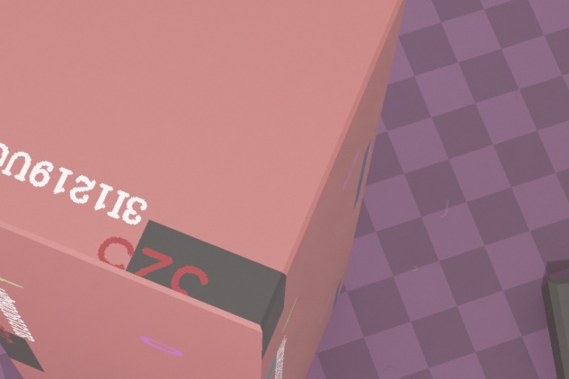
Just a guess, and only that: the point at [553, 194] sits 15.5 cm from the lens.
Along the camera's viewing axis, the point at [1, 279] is 28.6 cm out.
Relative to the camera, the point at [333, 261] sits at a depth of 35.8 cm.
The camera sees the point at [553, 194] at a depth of 45.9 cm.
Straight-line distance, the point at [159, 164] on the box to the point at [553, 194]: 23.4 cm.
